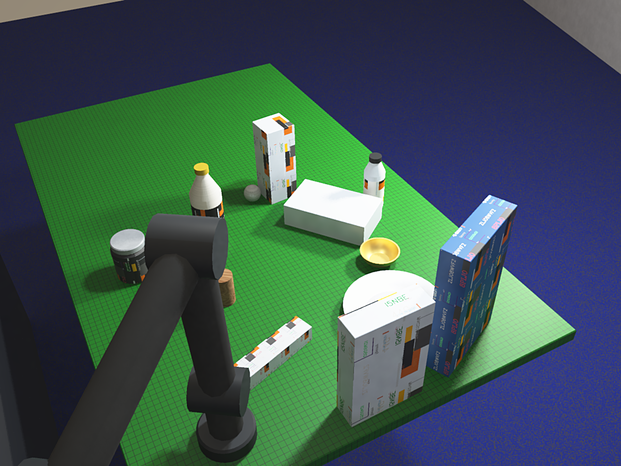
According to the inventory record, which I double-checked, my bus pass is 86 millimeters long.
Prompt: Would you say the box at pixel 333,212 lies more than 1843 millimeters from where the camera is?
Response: no

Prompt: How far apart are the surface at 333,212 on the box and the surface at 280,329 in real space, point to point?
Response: My estimate is 360 millimeters.

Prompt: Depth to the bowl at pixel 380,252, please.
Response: Somewhere near 1428 millimeters.

